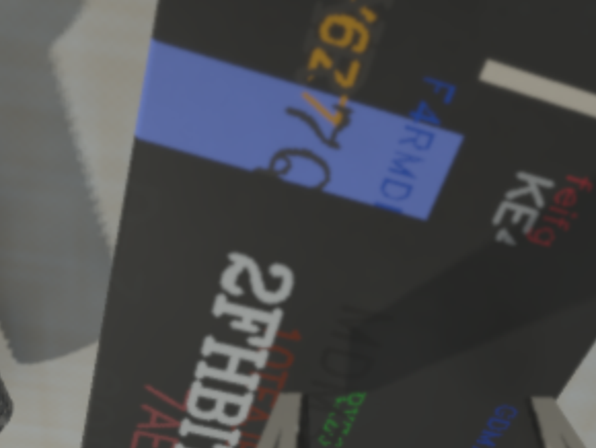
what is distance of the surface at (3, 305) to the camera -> About 6.8 in.
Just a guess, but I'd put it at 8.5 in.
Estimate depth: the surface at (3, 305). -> 6.8 in or so.
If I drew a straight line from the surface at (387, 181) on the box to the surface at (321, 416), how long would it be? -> approx 1.9 in
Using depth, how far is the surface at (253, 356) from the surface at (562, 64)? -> The distance is about 2.5 in.
